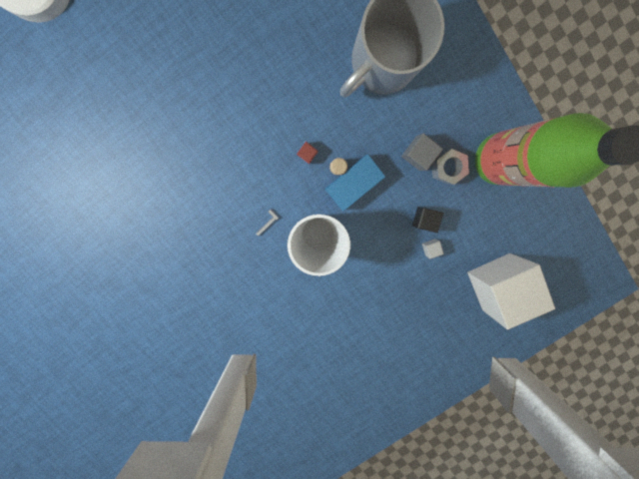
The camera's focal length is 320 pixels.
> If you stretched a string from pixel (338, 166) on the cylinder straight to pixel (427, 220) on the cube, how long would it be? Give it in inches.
5.2 in
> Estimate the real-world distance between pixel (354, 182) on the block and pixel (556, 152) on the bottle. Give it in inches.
8 in
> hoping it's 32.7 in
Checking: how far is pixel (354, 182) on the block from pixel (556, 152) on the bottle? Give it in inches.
8 in
